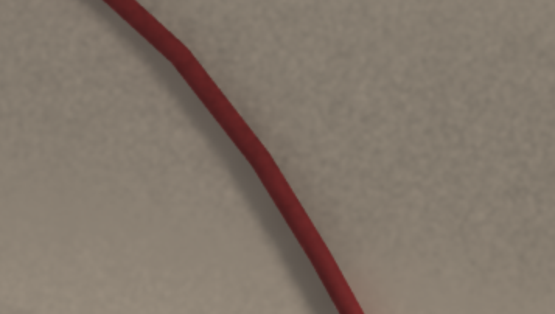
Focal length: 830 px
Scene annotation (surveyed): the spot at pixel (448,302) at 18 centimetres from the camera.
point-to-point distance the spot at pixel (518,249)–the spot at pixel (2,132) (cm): 12
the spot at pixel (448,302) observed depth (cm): 18
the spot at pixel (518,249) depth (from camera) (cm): 18
